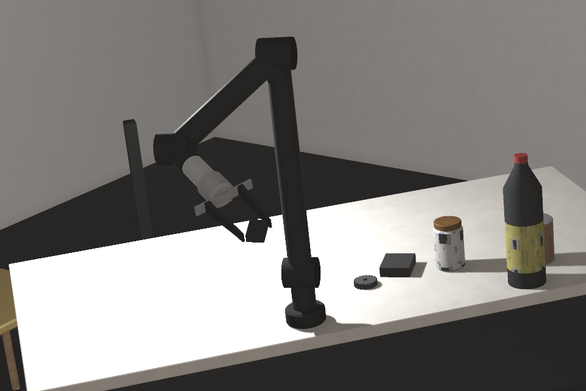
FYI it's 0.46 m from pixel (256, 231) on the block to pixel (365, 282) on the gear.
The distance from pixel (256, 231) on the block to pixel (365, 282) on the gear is 0.46 m.
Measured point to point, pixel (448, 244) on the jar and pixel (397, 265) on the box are 0.1 m apart.
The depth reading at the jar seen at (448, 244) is 2.51 m.
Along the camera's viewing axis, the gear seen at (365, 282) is 2.5 m out.
